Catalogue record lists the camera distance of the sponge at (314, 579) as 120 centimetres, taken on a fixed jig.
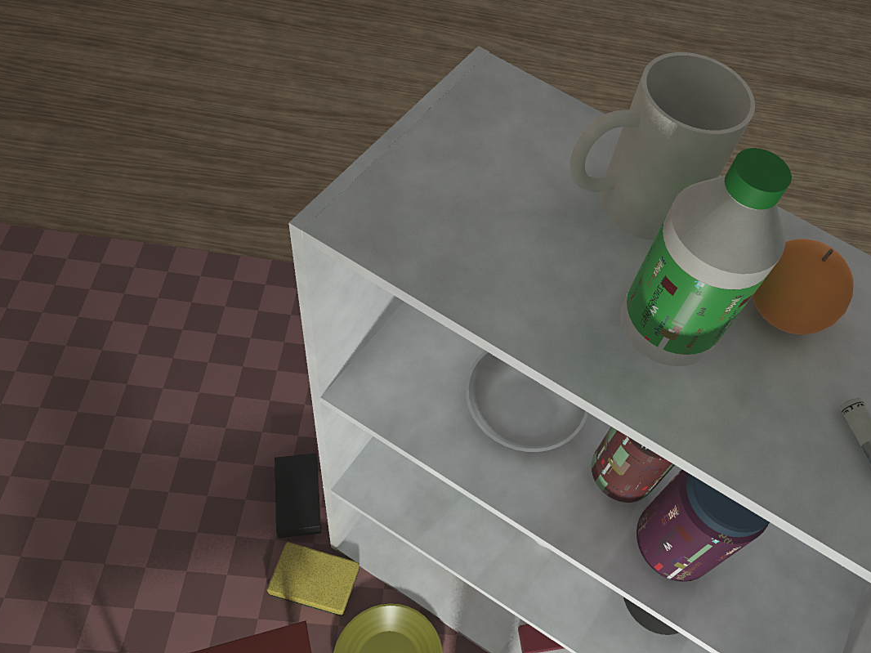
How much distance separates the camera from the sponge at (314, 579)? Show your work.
Depth ≈ 120.0 cm (your figure)
Answer: 120.0 cm
